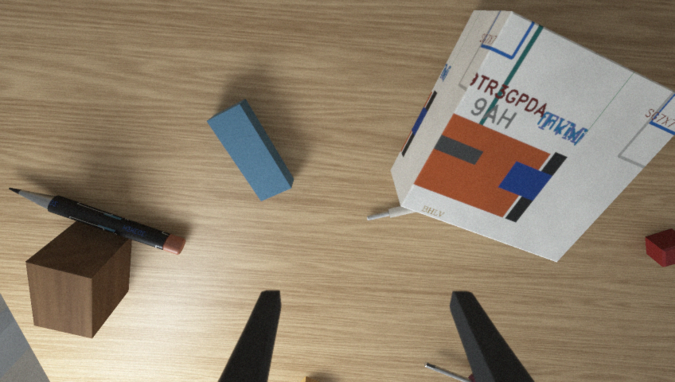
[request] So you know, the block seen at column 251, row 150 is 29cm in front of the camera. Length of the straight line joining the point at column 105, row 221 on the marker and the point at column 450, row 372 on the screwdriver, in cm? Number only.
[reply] 44.6
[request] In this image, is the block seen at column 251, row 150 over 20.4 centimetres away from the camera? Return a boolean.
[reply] true
